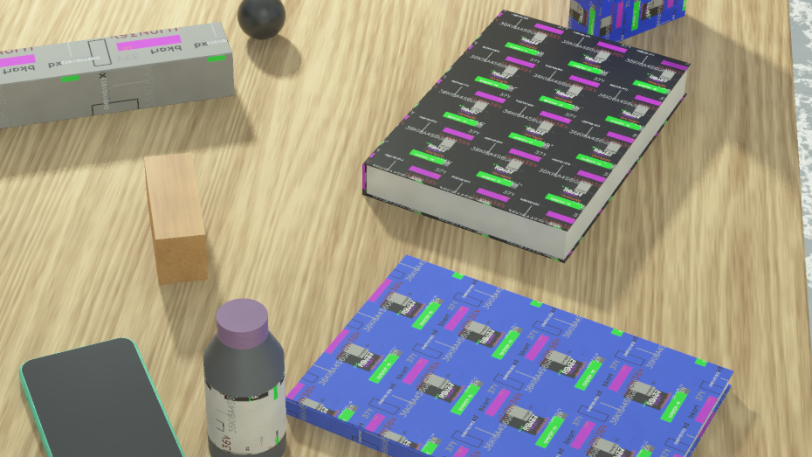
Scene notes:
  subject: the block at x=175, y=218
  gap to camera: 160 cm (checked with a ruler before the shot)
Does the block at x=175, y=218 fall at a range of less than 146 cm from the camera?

no

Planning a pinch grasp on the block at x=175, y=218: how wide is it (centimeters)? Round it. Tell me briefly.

4 cm

